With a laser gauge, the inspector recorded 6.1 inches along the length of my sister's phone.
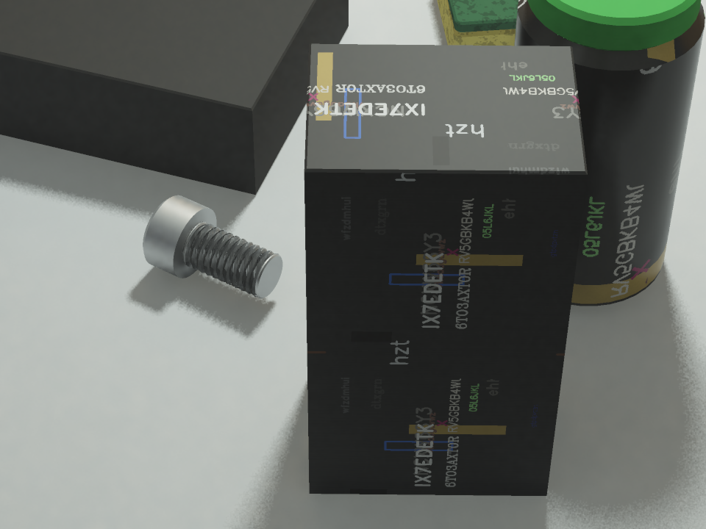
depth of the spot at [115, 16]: 32.5 inches
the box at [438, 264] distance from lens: 24.2 inches
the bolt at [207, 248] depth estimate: 29.9 inches
